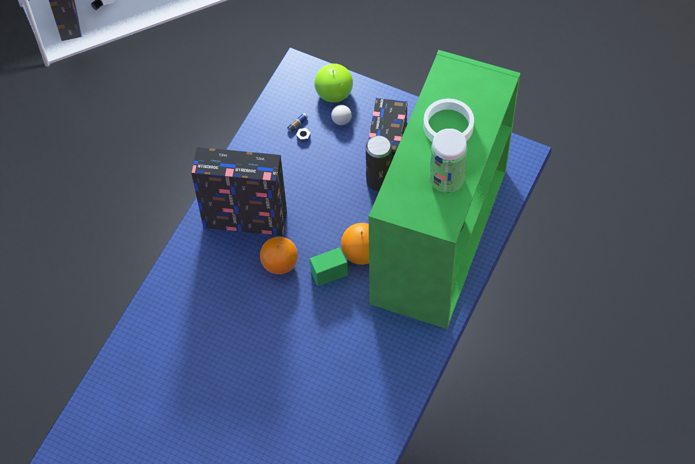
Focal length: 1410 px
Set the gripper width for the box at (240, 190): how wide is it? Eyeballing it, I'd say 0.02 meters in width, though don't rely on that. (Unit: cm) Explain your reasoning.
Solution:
Distance: about 275.3 cm
Edges: (194, 187), (285, 195)
Apparent span = sqrt((285 - 194)^2 + (195 - 187)^2) = 91 px
True span = distance * apparent span / focal length = 275.3 * 91 / 1410 = 17.8 cm
